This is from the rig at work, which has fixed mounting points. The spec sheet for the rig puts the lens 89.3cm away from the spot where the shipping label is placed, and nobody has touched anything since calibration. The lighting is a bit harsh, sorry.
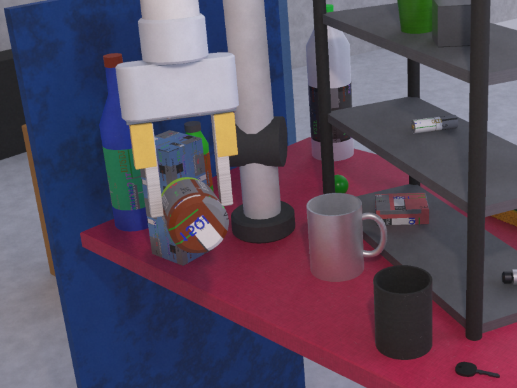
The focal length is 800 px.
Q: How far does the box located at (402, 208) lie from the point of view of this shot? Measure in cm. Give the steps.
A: True size: about 8.6 cm
Edge pixels: (376, 209), (428, 208)
Apparent size = sqrt((428 - 376)^2 + (209 - 208)^2) = 52 px
Depth = focal length * true size / apparent size = 800 * 8.6 / 52 = 132.3 cm
